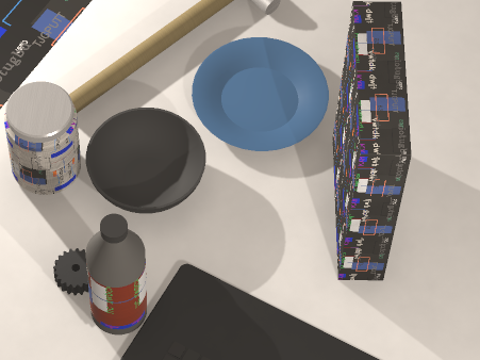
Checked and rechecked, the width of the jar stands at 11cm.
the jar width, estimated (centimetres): 11
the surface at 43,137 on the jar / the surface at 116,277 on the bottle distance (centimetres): 28
